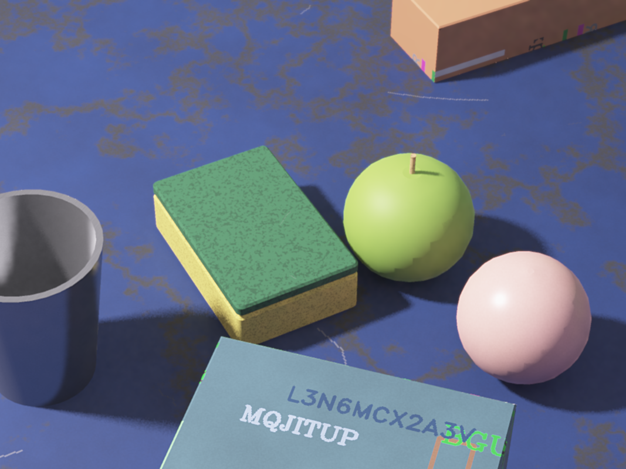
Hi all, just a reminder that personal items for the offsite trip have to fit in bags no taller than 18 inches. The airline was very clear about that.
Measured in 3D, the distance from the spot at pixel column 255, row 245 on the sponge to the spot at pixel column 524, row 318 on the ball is 5.1 inches.
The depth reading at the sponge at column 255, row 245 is 26.5 inches.
